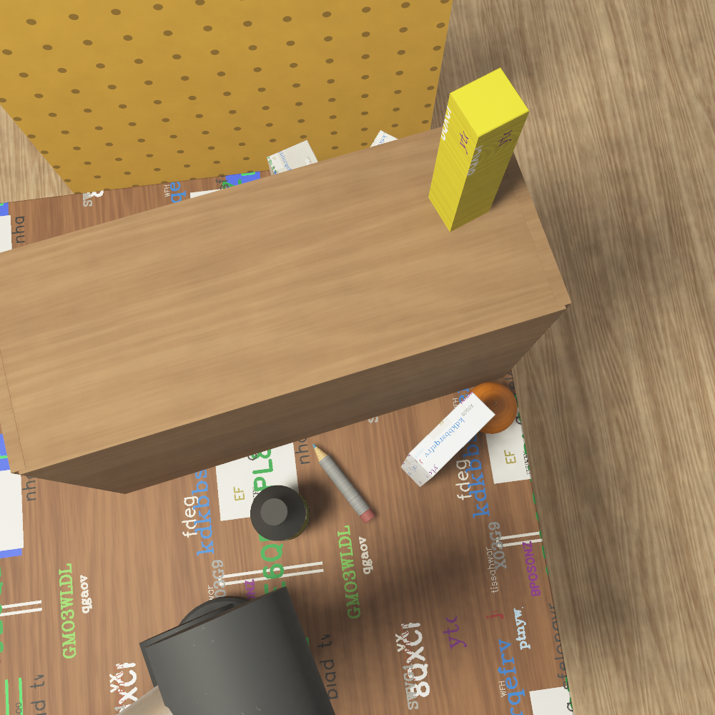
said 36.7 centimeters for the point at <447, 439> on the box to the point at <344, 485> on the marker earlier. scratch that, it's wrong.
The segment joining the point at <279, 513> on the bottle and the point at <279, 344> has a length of 24.5 centimeters.
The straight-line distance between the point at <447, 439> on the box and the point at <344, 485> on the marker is 20.3 centimeters.
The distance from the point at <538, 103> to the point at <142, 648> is 169.9 centimeters.
